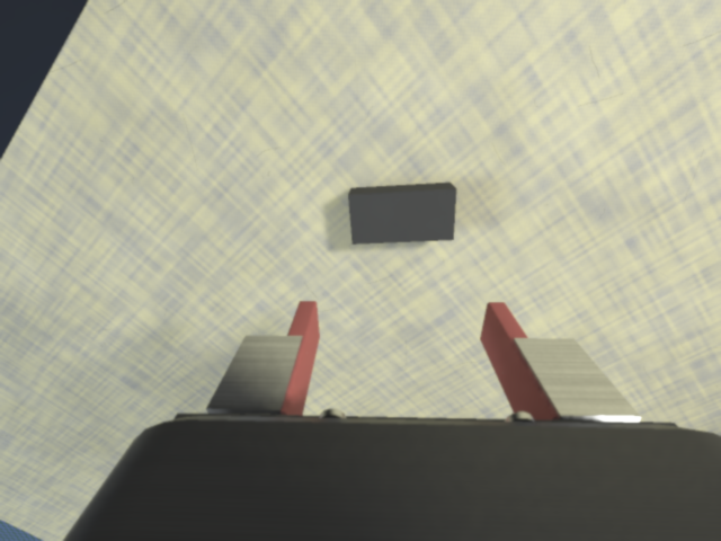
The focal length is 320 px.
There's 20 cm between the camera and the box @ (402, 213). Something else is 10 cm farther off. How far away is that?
Going by the figure you gave, it's 30 cm.
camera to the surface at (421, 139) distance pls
20.2 cm.
